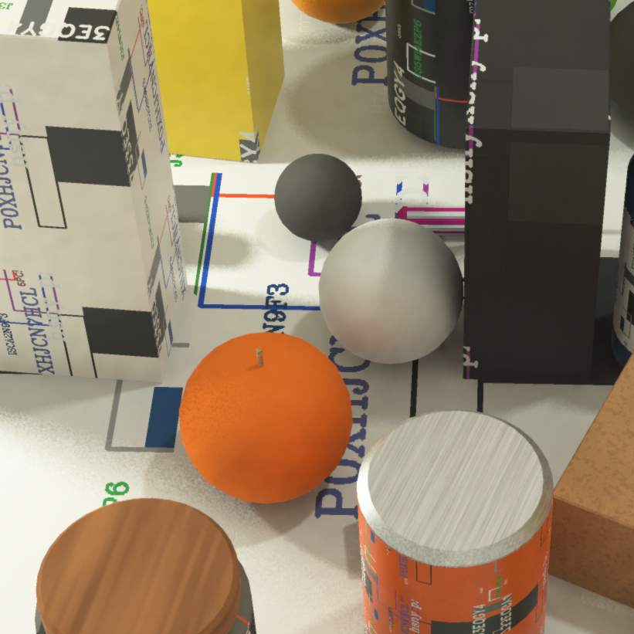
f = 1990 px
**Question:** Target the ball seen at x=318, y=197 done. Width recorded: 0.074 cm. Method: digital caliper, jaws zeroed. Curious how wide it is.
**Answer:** Roughly 4.2 cm. The 0.074 cm figure must have the wrong number or unit.

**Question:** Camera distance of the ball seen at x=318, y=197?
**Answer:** About 94.9 cm

